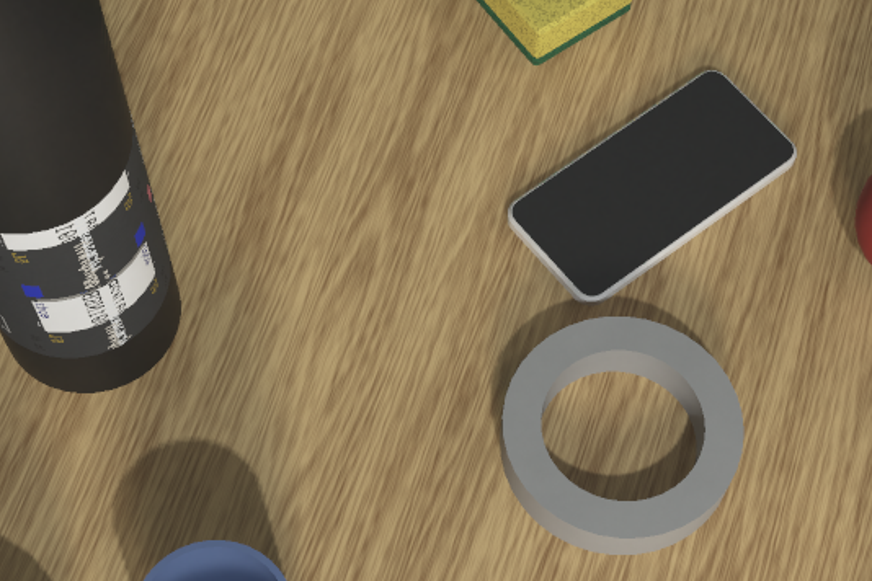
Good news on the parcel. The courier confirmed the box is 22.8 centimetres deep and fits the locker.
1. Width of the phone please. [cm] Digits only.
6.9
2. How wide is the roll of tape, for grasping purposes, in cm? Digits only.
11.1
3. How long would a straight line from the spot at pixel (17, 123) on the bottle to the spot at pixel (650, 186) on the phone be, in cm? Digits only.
35.8
